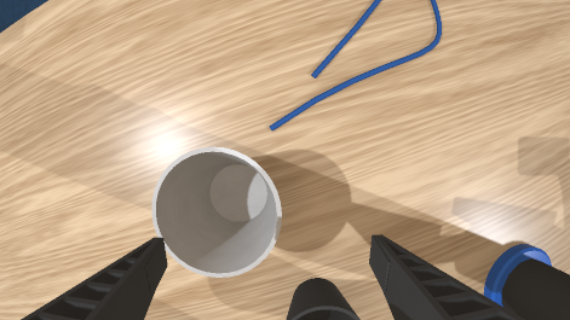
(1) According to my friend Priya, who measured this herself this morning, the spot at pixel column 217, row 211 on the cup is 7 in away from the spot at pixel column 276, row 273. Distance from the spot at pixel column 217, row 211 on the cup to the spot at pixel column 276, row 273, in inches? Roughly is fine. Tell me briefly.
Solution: Straight line: 7 in.
